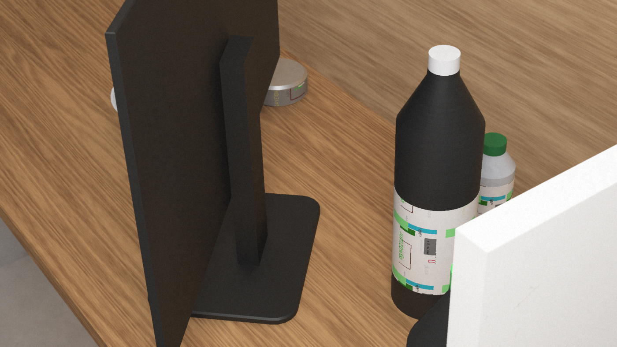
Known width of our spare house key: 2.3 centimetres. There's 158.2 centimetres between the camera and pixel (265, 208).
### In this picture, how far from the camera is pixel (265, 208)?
The camera is 158.2 centimetres from pixel (265, 208).

